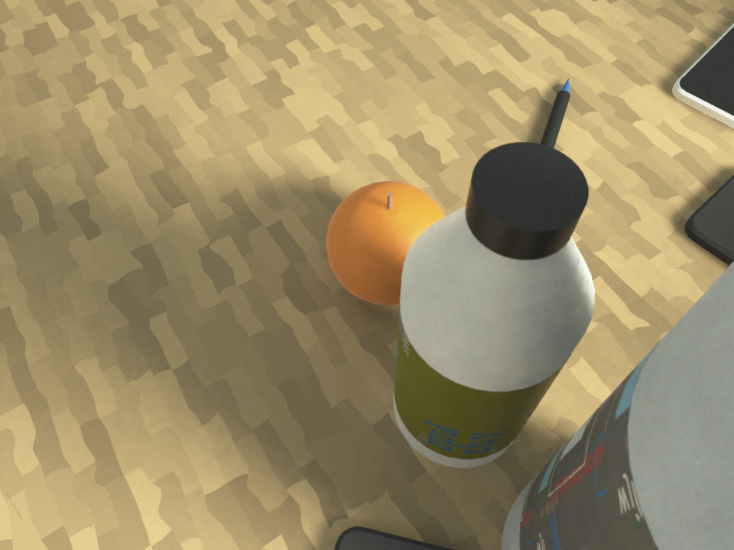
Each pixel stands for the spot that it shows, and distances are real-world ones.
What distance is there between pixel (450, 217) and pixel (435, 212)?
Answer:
I get 10.4 cm.
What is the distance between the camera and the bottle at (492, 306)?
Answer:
Roughly 17.3 cm from the viewpoint.
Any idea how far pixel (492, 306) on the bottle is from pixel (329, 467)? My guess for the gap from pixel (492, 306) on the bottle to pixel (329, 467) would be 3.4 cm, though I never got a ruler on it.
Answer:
Somewhere around 14.4 cm.
